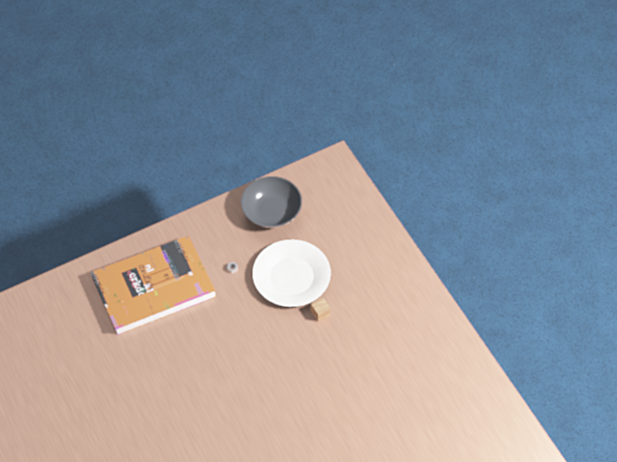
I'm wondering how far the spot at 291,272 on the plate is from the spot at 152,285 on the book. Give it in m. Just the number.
0.28
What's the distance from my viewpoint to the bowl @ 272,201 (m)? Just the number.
2.94
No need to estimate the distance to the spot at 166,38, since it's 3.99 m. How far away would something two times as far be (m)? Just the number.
7.98
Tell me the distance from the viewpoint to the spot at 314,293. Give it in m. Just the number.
2.81
